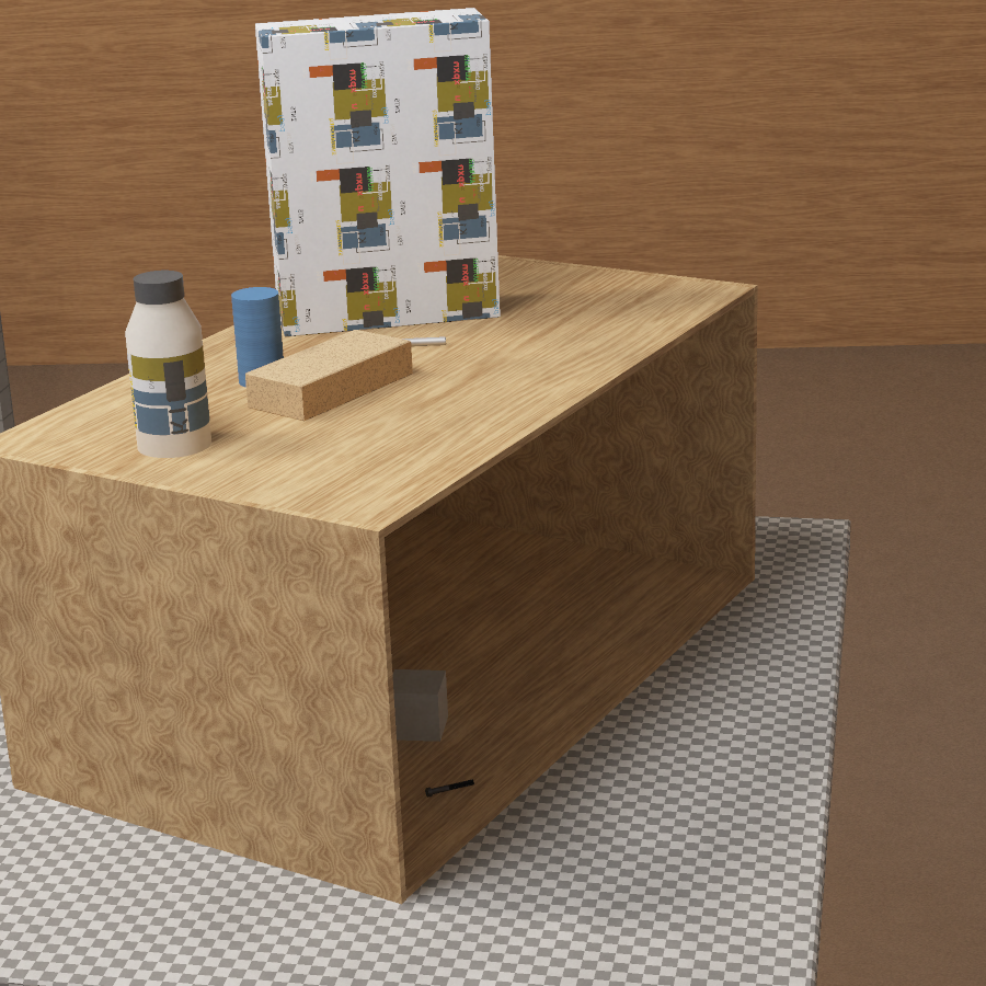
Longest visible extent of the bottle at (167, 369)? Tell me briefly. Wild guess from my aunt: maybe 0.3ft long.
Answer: Somewhere around 0.4ft.
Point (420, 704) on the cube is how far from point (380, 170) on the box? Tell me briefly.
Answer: The distance is about 1.2ft.
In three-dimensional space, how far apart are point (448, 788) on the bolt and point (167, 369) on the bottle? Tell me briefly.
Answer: Straight line: 1.1ft.
